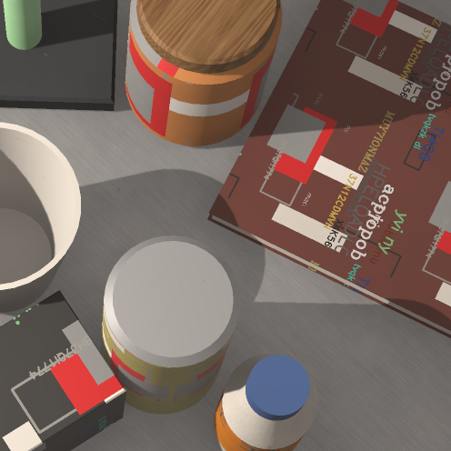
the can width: 6.3 cm.
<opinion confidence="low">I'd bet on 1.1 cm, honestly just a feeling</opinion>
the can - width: 6.3 cm.
